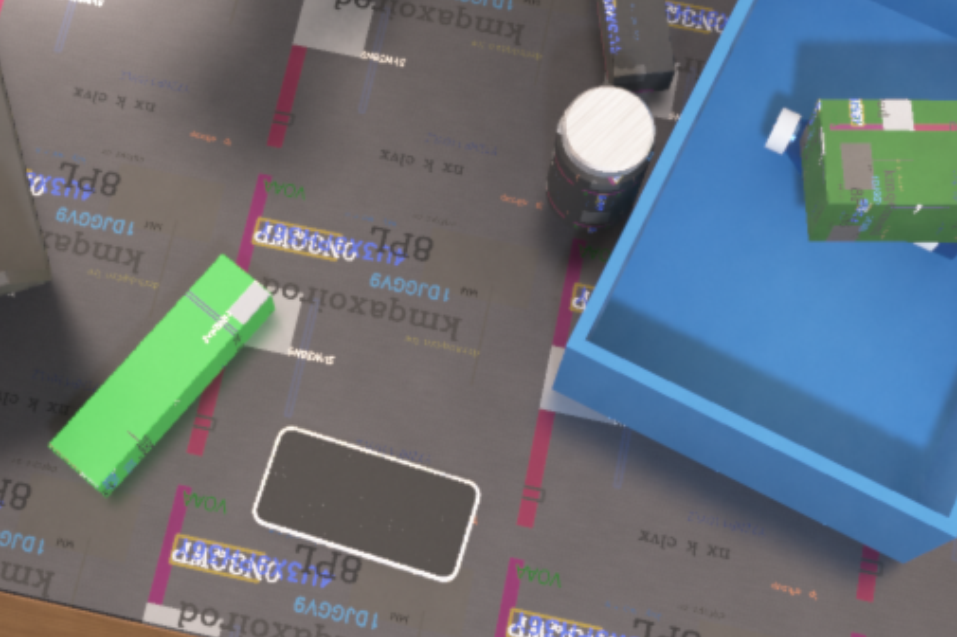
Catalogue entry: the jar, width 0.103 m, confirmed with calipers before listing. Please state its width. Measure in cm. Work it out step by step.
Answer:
True span = 10.3 cm (as stated)
Answer: 10.3 cm
